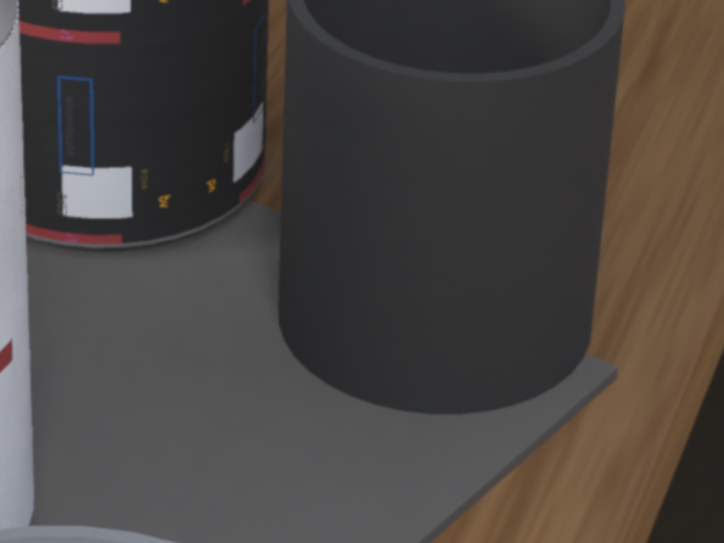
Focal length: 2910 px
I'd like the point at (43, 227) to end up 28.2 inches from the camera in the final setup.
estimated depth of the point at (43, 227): 25.6 inches
